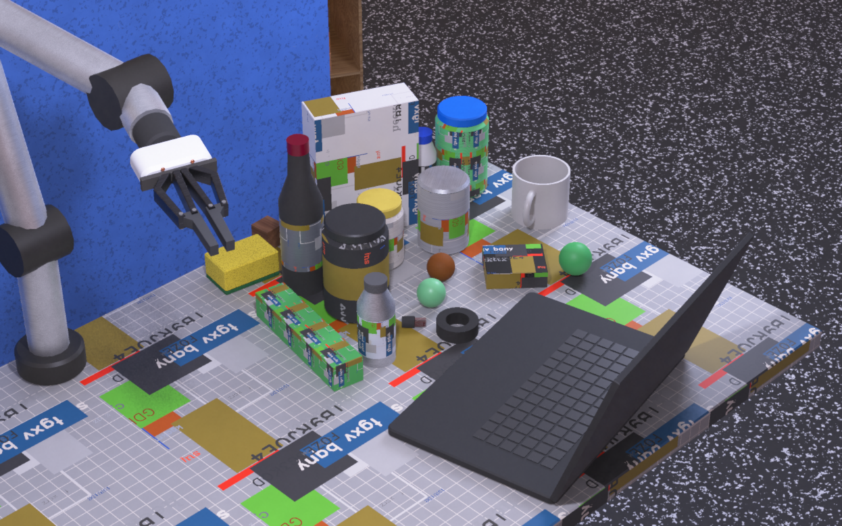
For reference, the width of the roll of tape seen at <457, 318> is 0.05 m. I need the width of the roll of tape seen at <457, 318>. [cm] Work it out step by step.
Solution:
Physical span = 5.0 cm (as stated)
So the width is 5.0 cm.
